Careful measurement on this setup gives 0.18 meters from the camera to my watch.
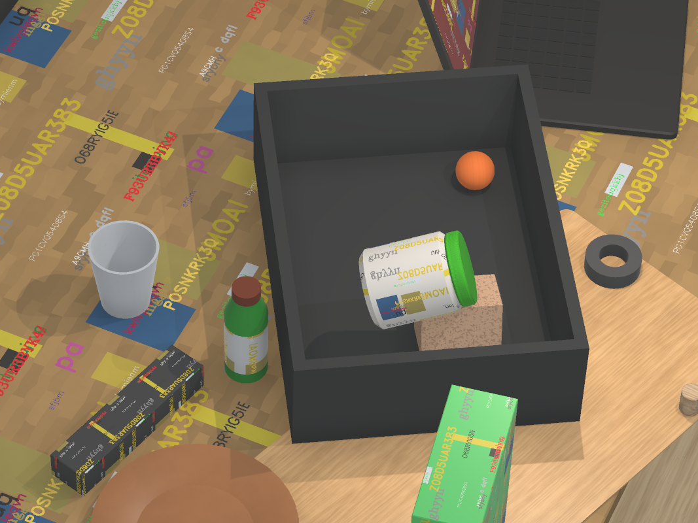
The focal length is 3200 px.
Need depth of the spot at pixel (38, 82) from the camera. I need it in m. 3.62 meters
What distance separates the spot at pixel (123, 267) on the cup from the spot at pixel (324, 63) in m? 0.39 meters
